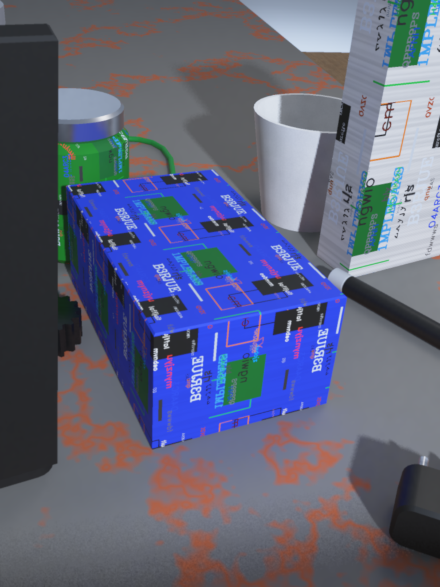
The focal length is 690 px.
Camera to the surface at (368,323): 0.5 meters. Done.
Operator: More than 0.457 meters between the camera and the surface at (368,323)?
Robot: Yes.
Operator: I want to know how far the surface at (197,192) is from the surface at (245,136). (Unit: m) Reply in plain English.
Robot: It comes to 0.358 meters.
